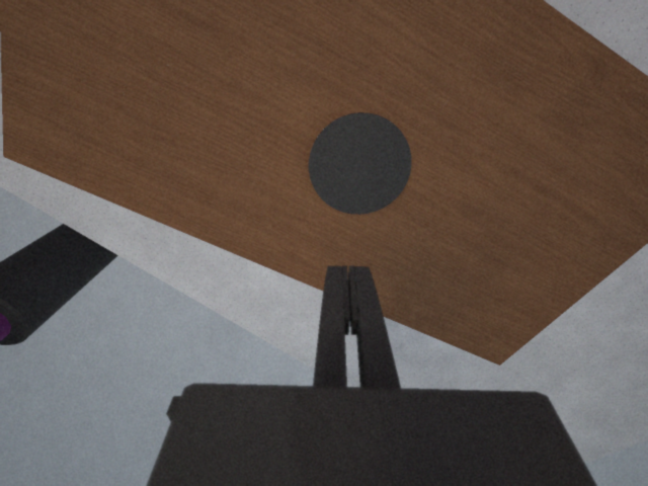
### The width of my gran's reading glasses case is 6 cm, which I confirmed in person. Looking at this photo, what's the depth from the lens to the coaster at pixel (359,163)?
The depth is 28 cm.

